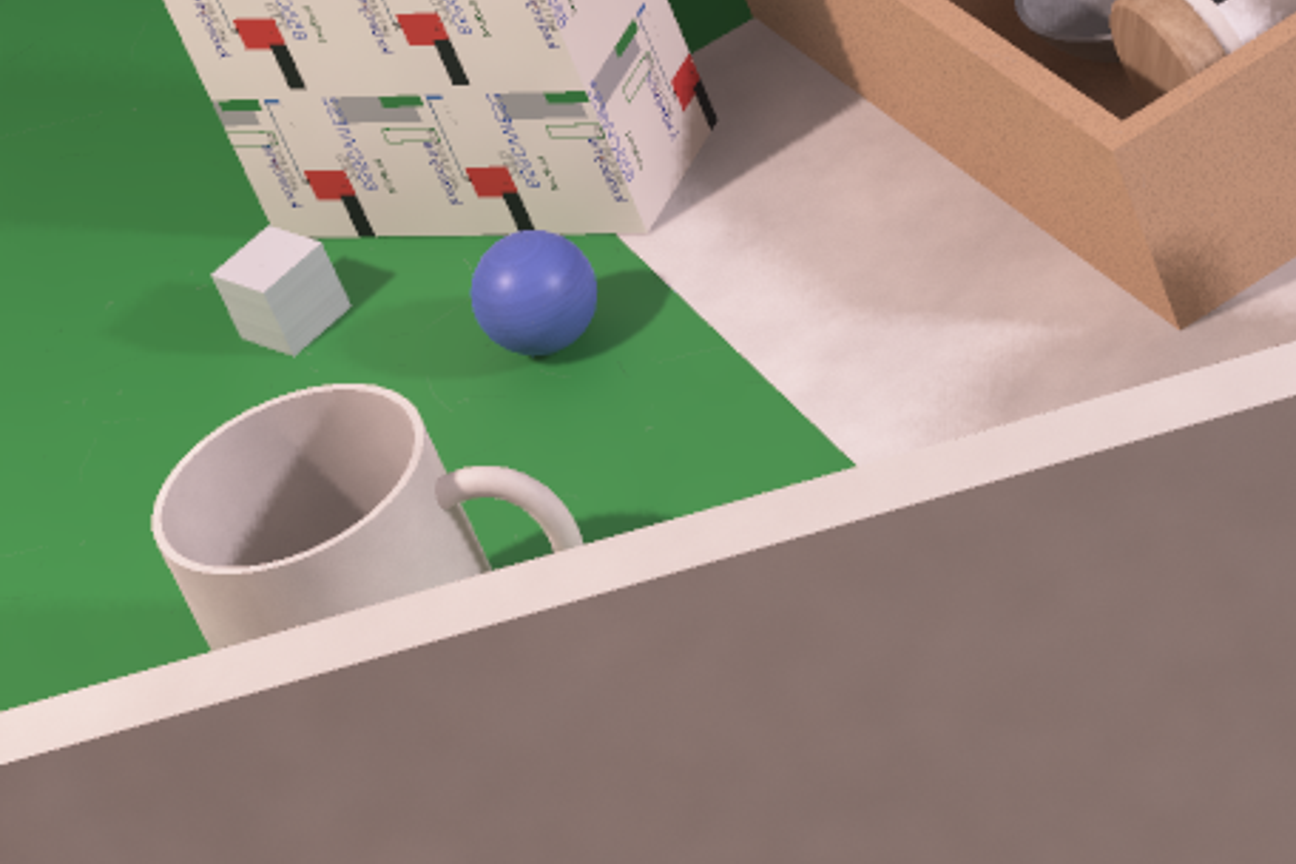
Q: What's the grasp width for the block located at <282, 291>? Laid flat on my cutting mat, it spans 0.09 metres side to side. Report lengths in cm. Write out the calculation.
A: Actual span ≈ 9.0 cm (given)
Answer: 9.0 cm
